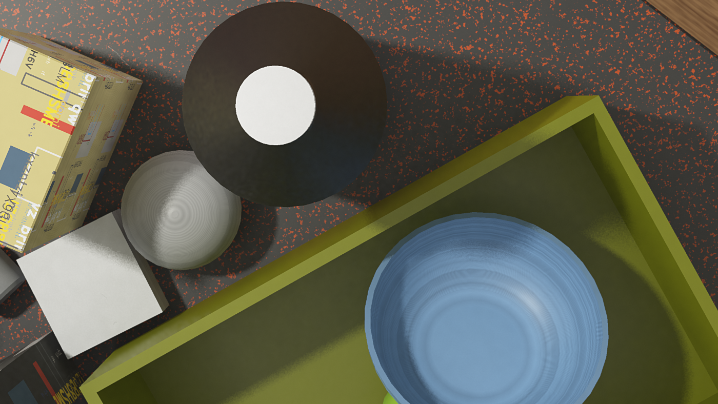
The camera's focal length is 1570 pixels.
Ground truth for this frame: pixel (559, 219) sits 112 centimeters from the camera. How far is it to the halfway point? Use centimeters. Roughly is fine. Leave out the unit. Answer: 56
